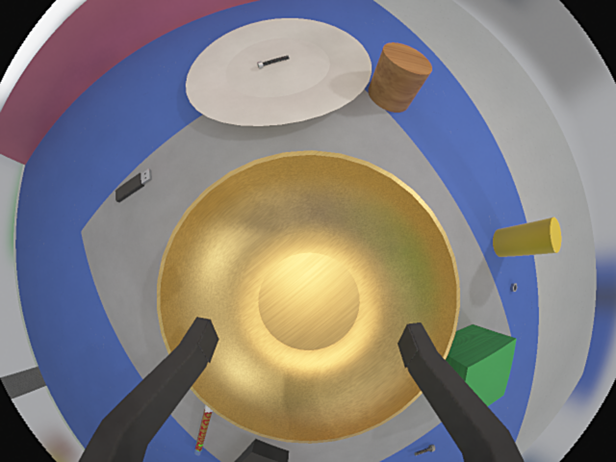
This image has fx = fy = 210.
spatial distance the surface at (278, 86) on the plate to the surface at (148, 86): 202 mm
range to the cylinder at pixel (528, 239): 118 mm
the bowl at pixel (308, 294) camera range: 155 mm
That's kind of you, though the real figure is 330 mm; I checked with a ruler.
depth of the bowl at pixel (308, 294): 330 mm
